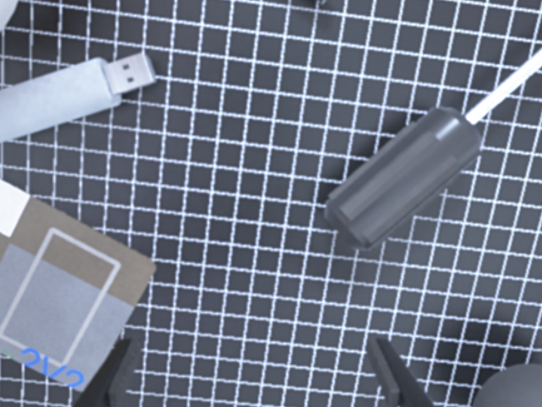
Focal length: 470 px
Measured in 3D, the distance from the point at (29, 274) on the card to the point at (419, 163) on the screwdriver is 12.4 cm.
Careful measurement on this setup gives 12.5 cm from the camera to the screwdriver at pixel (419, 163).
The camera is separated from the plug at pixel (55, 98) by 12.3 cm.
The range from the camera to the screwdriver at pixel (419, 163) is 12.5 cm.
